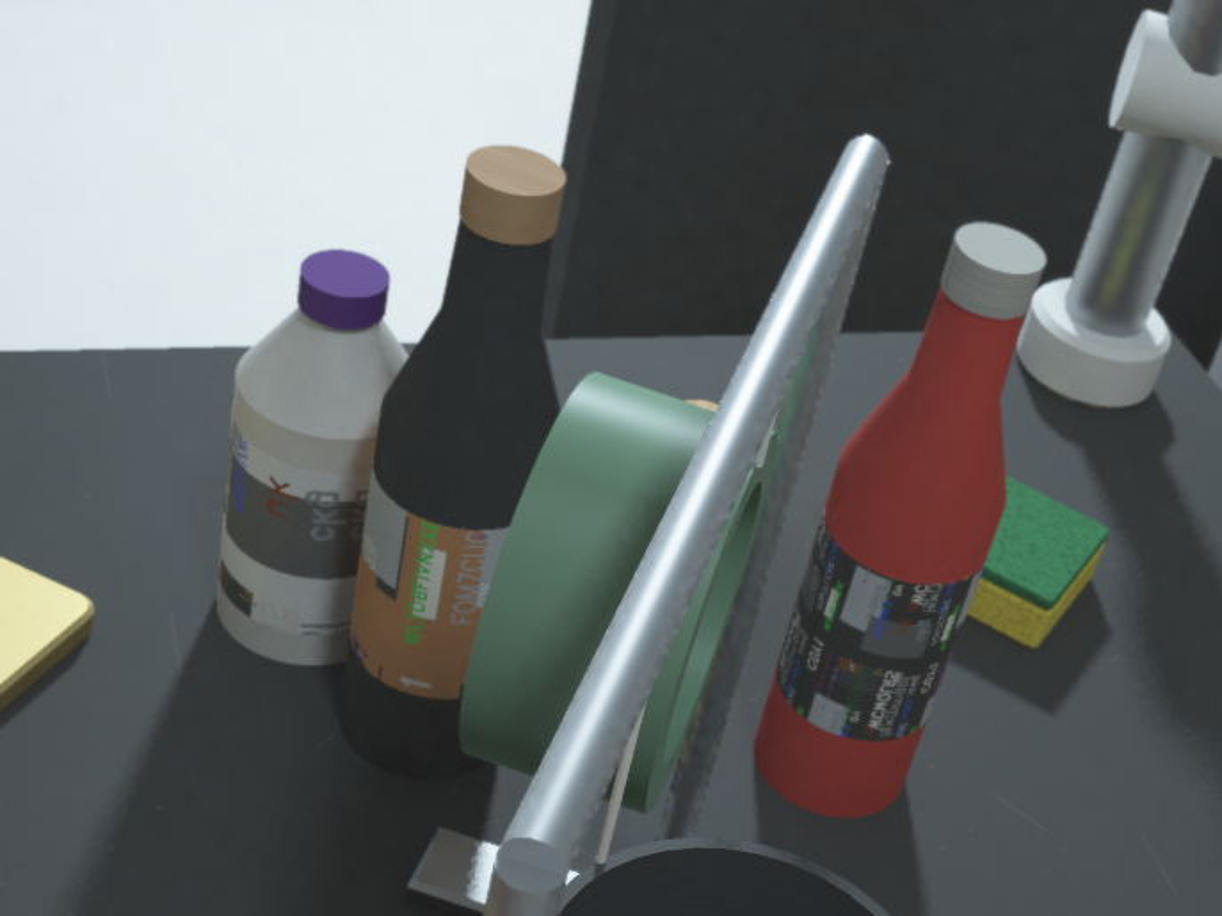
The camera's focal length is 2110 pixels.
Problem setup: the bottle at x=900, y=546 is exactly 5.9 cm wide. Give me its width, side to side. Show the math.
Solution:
Physical size ~ 5.9 cm, as given
Answer: 5.9 cm
